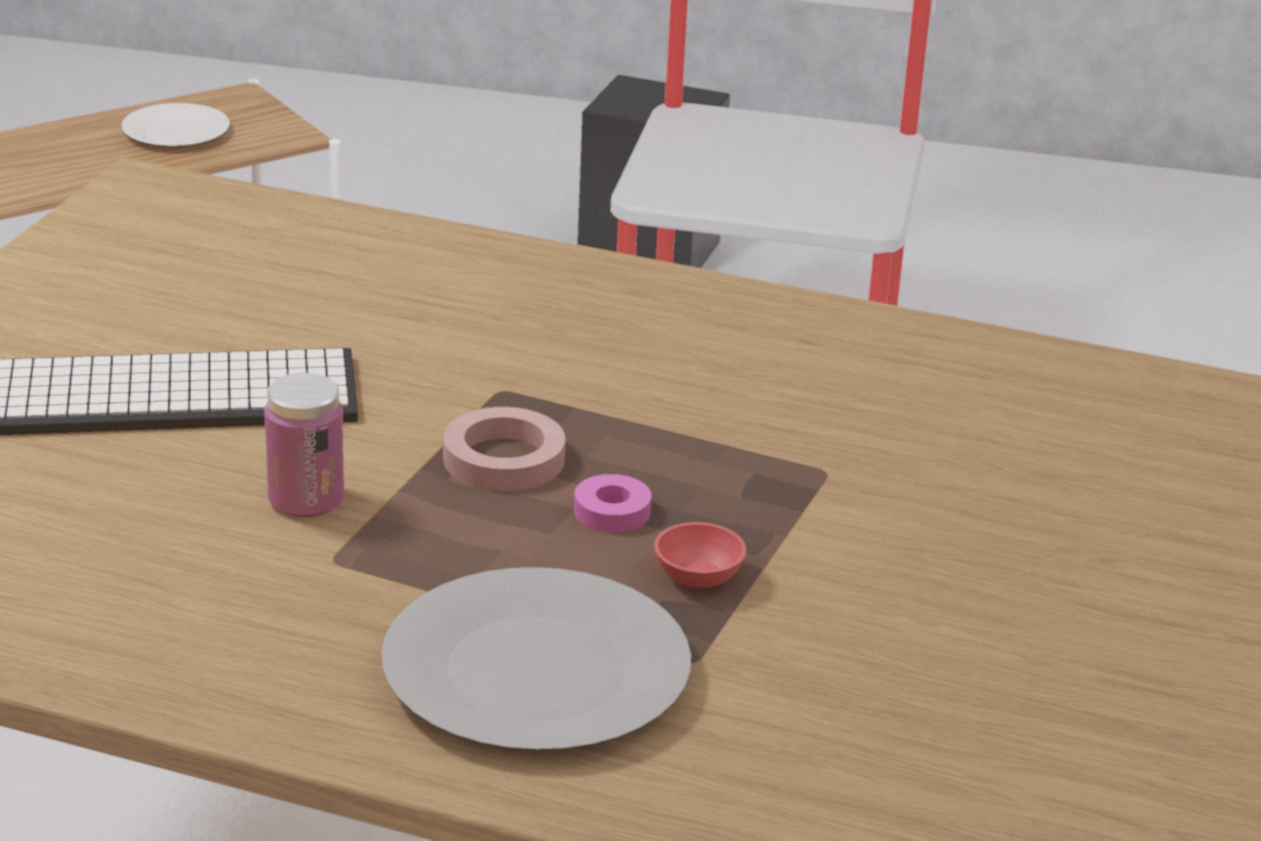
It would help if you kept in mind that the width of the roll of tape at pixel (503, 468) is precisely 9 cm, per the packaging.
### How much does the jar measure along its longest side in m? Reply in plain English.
It's 0.1 m long.

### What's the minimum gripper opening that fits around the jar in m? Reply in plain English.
0.05 m

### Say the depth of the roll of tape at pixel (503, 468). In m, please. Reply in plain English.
That's 1.79 m.

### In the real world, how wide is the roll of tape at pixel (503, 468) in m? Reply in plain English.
According to the information above, 0.09 m.

